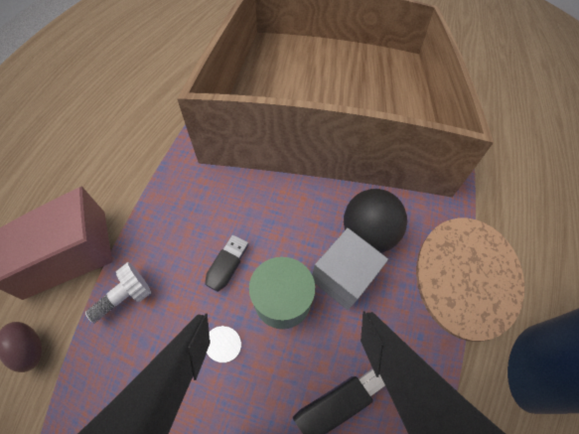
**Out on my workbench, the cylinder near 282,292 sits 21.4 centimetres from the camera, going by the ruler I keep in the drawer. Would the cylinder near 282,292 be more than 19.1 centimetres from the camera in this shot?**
yep

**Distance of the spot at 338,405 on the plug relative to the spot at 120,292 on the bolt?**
I get 18.6 centimetres.

